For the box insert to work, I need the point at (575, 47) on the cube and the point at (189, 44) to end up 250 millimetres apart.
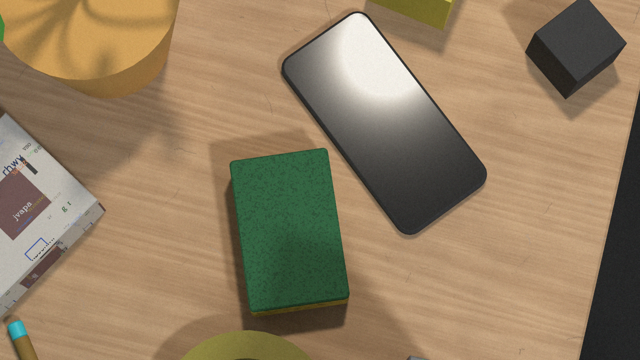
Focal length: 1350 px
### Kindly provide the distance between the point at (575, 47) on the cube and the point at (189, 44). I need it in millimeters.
Estimated: 256 millimetres.

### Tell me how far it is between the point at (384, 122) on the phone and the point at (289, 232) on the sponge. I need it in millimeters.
I get 102 millimetres.

